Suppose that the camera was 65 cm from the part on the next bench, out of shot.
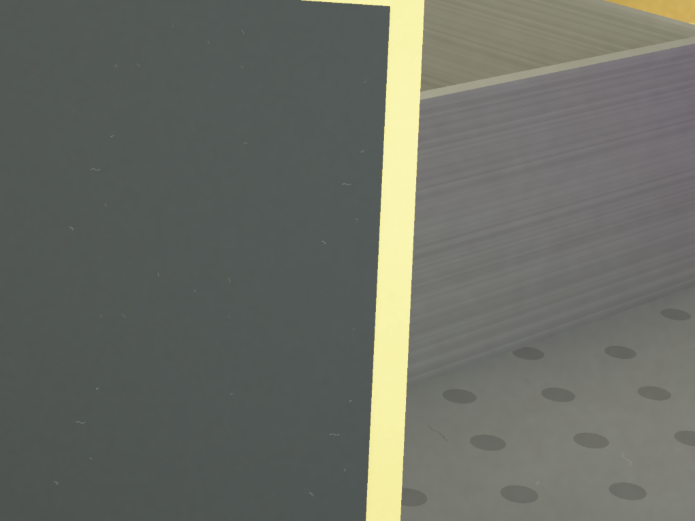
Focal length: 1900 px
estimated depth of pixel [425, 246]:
73.3 cm.
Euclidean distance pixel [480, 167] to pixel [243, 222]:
26.1 cm.
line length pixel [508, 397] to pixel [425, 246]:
7.1 cm.
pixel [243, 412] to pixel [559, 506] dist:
21 cm.
